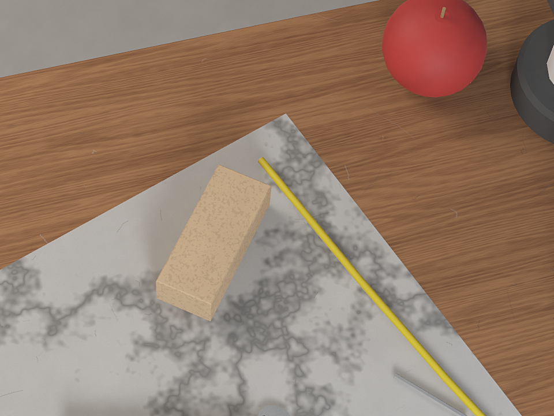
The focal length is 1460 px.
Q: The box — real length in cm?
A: Looks like 10.9 cm.
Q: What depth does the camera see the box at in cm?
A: Roughly 104.4 cm.
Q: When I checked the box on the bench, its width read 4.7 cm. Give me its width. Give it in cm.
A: 4.7 cm
